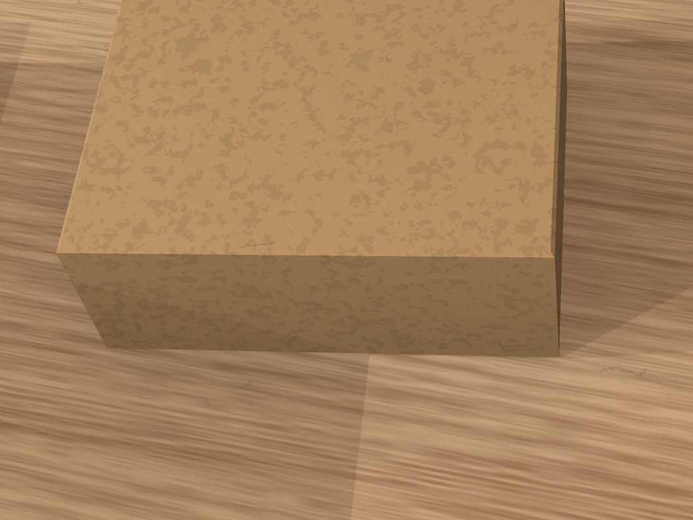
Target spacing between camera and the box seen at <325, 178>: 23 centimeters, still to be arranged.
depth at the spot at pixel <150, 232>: 30 centimeters.
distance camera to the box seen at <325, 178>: 30 centimeters.
